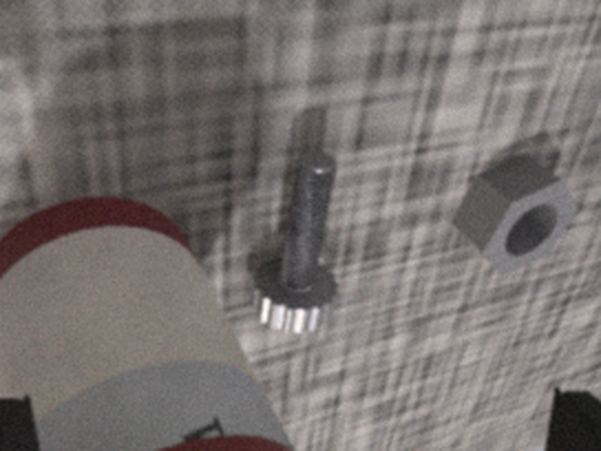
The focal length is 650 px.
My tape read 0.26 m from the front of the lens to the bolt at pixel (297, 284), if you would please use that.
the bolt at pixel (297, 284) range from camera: 0.26 m
